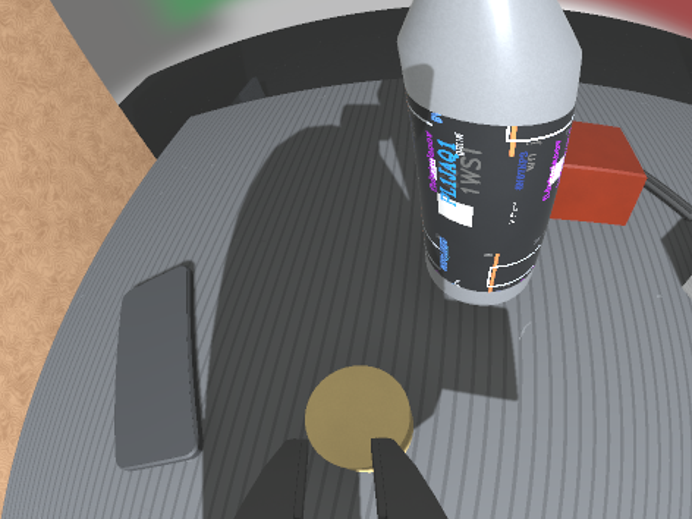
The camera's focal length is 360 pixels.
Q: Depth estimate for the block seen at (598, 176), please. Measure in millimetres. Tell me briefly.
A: 178 mm from the camera.
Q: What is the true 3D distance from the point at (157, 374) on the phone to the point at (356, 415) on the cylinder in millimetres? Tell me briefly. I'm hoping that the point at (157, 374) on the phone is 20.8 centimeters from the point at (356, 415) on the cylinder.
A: roughly 145 mm
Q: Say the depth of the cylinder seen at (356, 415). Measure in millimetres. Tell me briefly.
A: Looks like 144 mm.
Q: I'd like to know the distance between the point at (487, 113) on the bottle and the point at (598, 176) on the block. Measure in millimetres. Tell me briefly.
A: Looks like 133 mm.
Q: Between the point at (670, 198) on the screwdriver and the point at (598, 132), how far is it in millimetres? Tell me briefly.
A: 85 mm or so.
